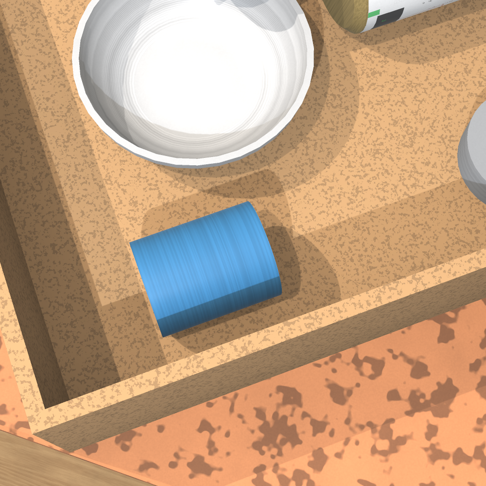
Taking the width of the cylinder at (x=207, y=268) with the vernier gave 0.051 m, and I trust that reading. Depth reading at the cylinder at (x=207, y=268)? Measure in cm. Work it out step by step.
True span ≈ 5.1 cm (from the question)
Edge pixels: (146, 289), (270, 246)
Apparent span = √((270 − 146)² + (289 − 246)²) = 131 px
Focal length ≈ 910 px
Depth = focal length × true span ÷ apparent span = 910 × 5.1 ÷ 131 = 35.4 cm
